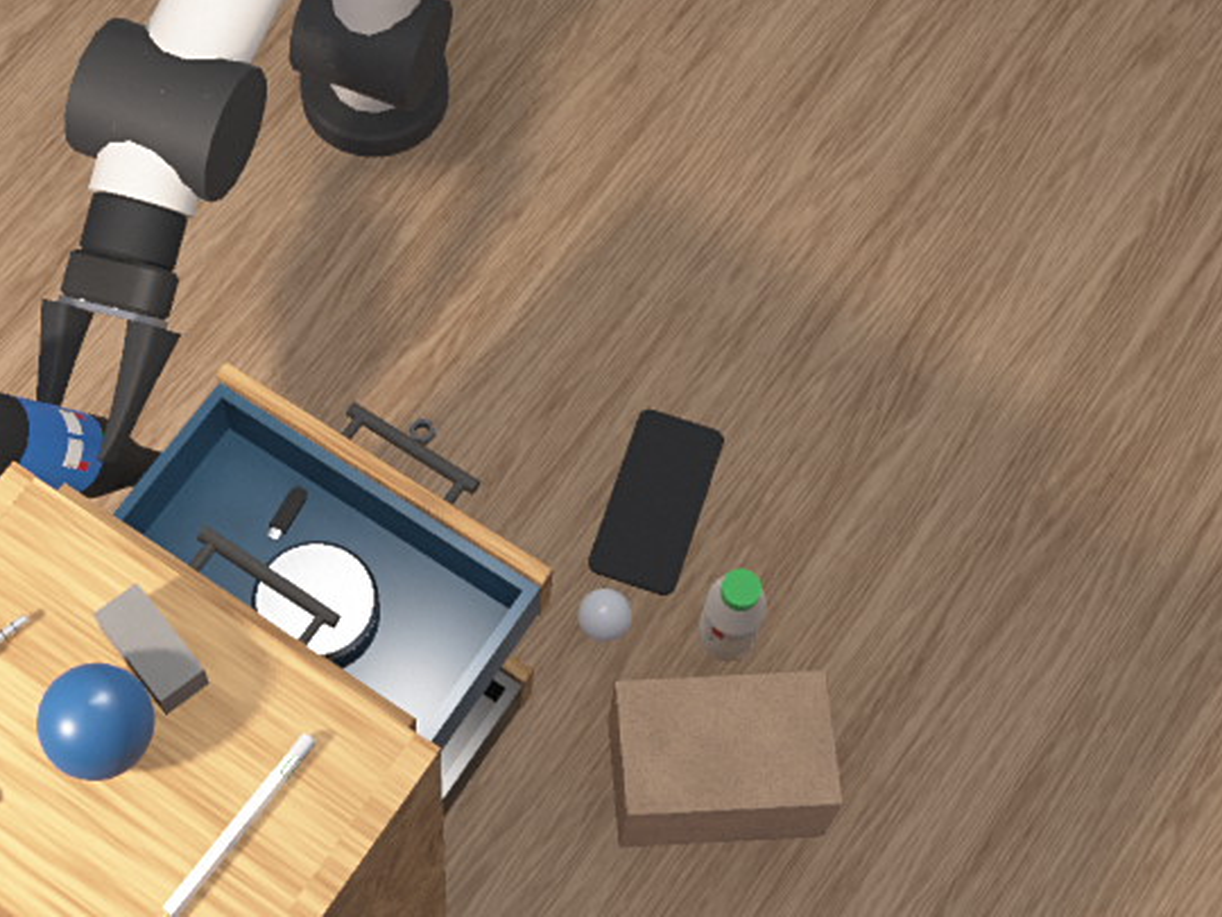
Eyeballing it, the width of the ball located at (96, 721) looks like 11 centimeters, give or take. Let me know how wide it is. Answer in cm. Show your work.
Depth ≈ 123.0 cm
Edge pixels: (37, 722), (155, 722)
Apparent size = 155 - 37 = 118 px
Focal length ≈ 2200 px
Actual size = depth × apparent size / focal length = 123.0 × 118 / 2200 = 6.6 cm
